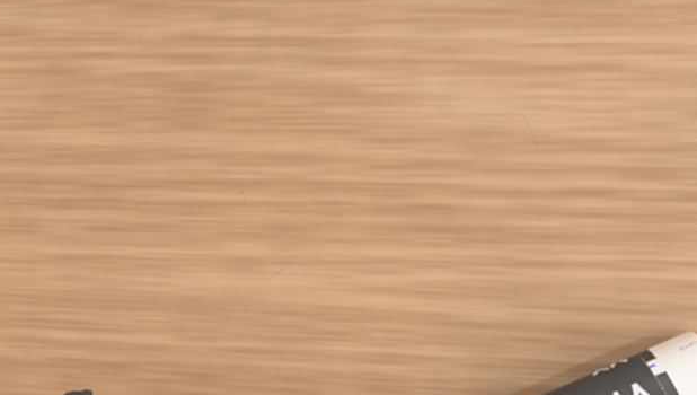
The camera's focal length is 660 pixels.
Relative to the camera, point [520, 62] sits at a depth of 18.7 centimeters.
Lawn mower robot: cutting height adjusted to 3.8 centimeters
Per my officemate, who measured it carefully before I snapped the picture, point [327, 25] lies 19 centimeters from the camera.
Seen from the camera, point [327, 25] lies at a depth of 19 centimeters.
